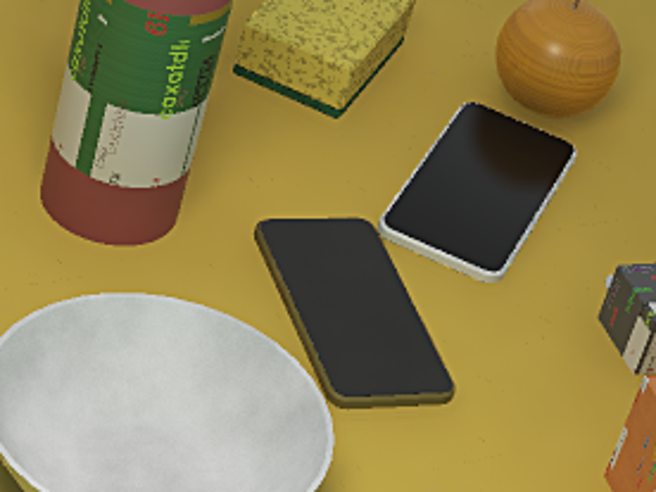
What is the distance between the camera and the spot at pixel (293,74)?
Around 1.51 meters.
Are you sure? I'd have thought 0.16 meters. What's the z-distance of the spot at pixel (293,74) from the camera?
1.51 meters.
